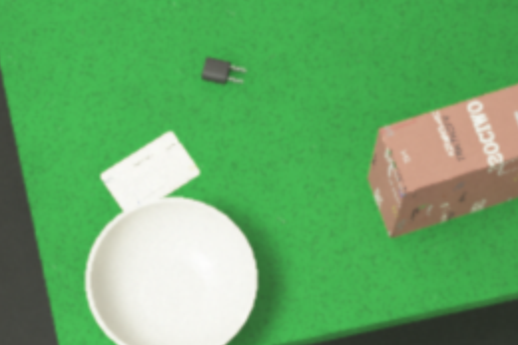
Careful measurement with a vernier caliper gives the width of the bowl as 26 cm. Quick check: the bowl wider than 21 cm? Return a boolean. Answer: True
